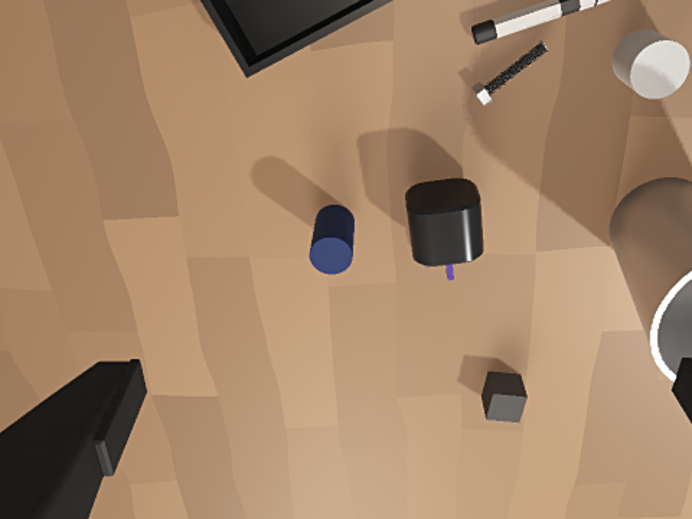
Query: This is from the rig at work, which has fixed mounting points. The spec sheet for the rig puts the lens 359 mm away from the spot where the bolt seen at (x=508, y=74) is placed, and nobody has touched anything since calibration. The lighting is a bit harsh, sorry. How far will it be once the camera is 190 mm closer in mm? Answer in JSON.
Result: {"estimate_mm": 169}
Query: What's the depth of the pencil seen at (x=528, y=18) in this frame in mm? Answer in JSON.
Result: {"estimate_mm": 342}
